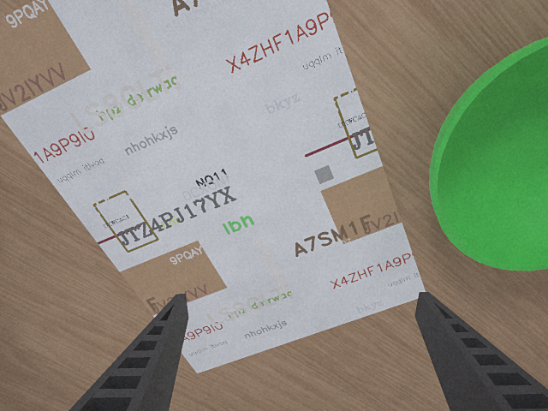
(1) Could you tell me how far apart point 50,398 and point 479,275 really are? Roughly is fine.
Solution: 39 centimetres
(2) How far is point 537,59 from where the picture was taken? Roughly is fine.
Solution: 22 centimetres
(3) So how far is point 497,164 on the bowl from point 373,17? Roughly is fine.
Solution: 13 centimetres
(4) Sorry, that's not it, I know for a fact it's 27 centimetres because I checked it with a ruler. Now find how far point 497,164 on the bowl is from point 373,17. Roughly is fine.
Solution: 27 centimetres
